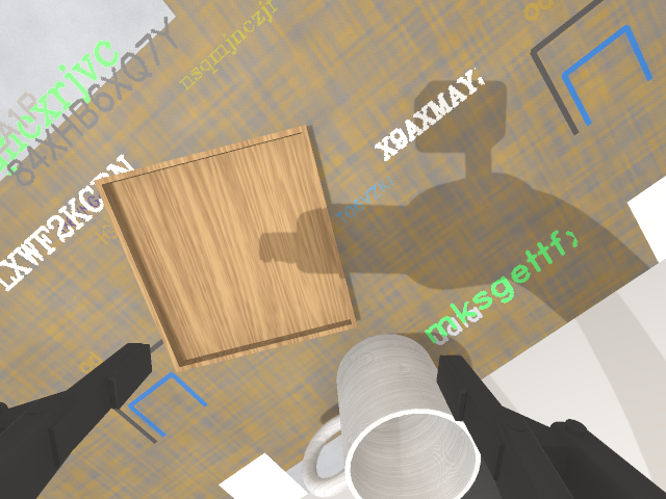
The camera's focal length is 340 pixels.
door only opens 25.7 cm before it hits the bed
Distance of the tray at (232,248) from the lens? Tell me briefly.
The camera sees the tray at (232,248) at a depth of 23.3 cm.
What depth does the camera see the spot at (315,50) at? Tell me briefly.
The spot at (315,50) sits 20.7 cm from the camera.
